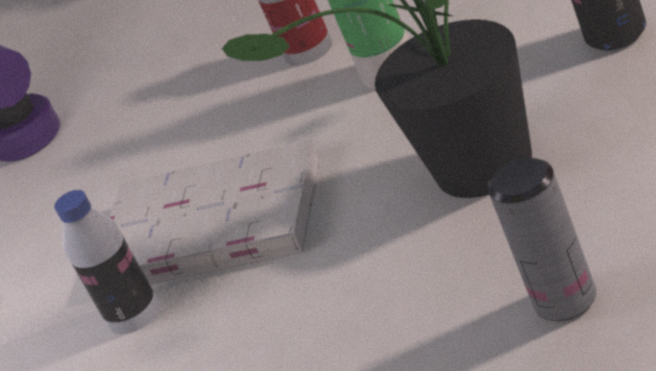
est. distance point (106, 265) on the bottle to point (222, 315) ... 0.11 m.
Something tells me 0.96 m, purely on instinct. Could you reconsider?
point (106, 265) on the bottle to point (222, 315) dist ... 0.11 m.
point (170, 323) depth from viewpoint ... 1.63 m.
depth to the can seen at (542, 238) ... 1.39 m.
